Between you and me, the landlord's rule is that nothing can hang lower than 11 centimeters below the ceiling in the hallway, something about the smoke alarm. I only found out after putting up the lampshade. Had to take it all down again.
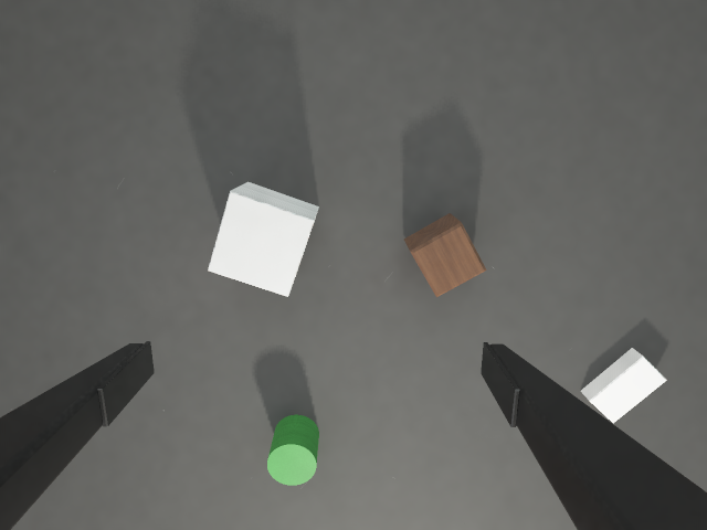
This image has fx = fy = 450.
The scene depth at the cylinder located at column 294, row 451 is 26.7 centimeters.
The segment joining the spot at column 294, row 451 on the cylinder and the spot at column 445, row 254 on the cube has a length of 14.5 centimeters.
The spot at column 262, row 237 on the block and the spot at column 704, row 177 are 24.5 centimeters apart.
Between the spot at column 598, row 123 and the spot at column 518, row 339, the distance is 13.1 centimeters.
